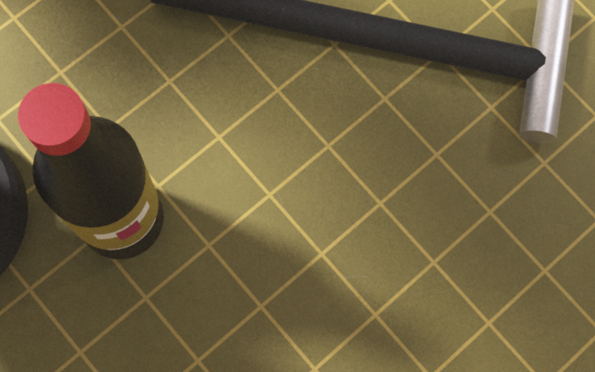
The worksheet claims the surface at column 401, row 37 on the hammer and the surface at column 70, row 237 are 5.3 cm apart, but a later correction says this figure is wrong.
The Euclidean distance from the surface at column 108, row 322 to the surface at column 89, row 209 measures 15.5 cm.
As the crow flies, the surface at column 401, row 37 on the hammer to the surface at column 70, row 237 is 27.7 cm.
